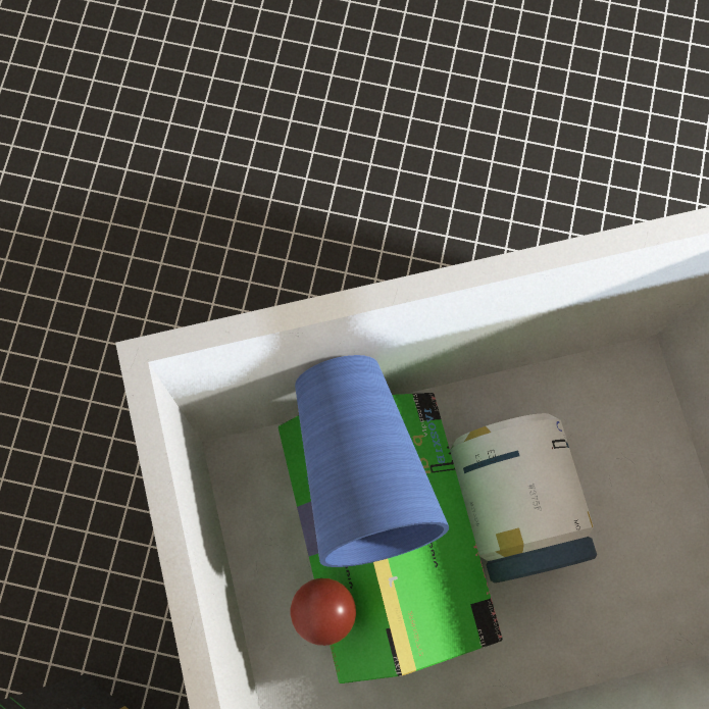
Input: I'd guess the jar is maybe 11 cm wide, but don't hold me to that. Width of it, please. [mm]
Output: approximately 76 mm
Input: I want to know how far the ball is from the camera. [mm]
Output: approximately 508 mm
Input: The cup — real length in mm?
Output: approximately 121 mm
